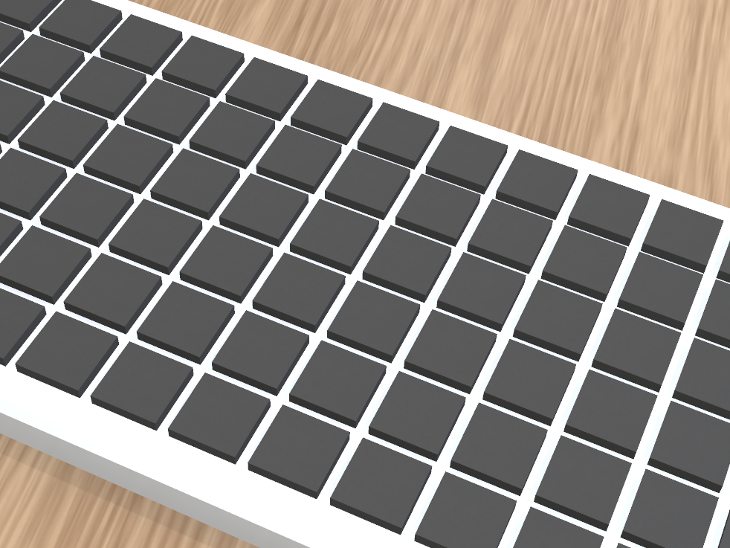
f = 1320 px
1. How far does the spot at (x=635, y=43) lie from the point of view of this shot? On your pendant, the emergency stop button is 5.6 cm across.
The spot at (x=635, y=43) sits about 38.8 cm away.
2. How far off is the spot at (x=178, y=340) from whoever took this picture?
Close to 29.4 cm.
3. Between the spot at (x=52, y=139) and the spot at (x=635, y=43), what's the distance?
Straight line: 17.2 cm.
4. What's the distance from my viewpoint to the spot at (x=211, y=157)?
That's 33.3 cm.
